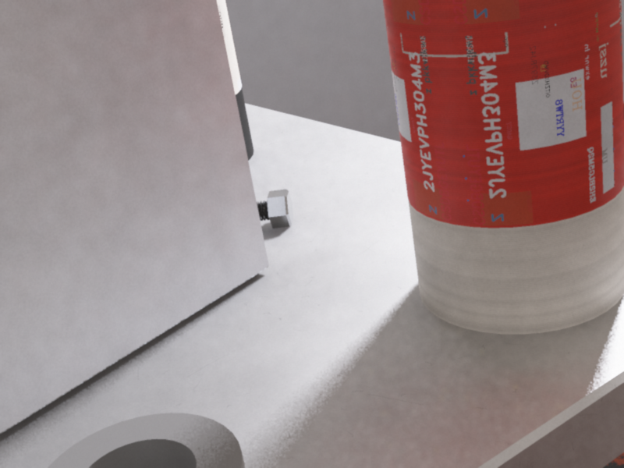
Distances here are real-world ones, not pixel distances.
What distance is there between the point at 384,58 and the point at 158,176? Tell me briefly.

277.9 cm or so.

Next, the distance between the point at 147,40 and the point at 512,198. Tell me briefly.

I'd say 13.7 cm.

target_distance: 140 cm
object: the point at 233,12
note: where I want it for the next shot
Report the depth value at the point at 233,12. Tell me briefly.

Approximately 280.2 cm.

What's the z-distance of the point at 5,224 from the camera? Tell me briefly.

28.5 cm or so.

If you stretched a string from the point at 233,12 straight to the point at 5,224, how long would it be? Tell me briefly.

Close to 261.4 cm.

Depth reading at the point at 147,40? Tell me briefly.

Approximately 31.5 cm.

